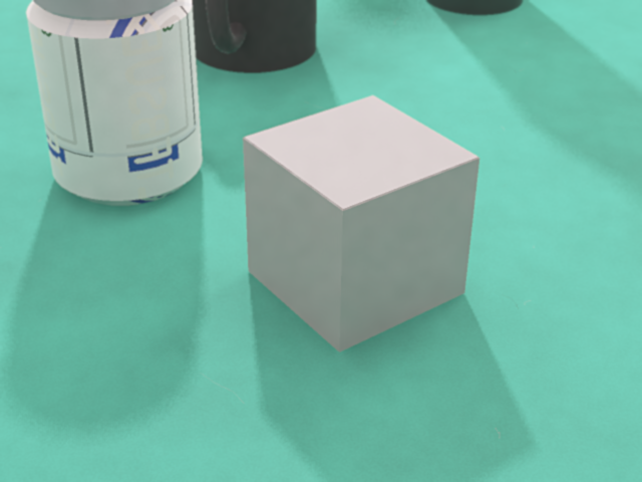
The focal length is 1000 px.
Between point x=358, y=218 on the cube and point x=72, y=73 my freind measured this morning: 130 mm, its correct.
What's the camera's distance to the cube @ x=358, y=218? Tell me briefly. 301 mm.
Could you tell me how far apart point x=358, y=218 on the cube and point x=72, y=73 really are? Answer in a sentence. It comes to 130 mm.
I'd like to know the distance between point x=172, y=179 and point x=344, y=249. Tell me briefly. 116 mm
